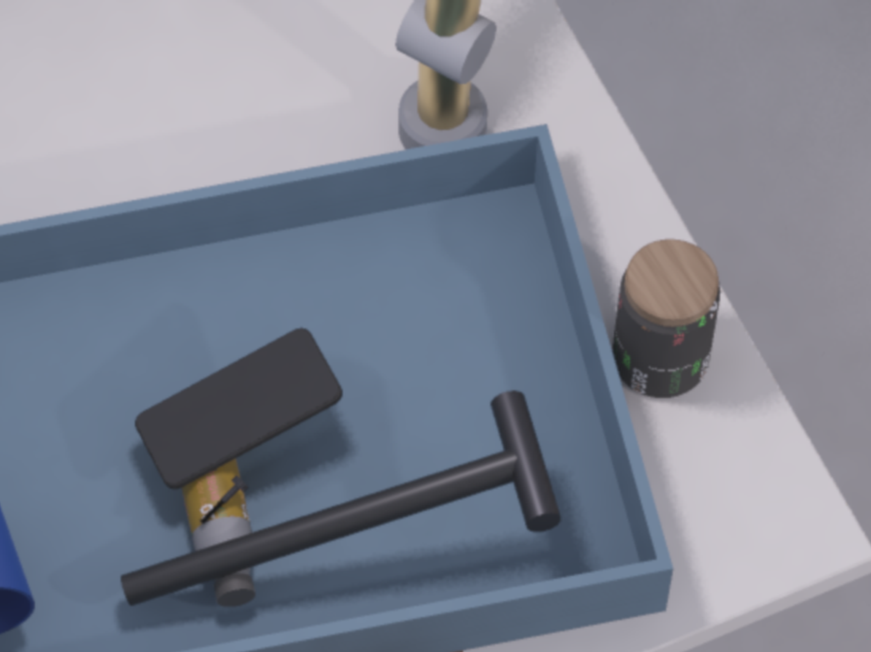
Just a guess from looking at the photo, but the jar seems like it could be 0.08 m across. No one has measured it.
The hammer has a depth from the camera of 2.85 m.
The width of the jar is 0.07 m.
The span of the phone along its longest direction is 0.15 m.
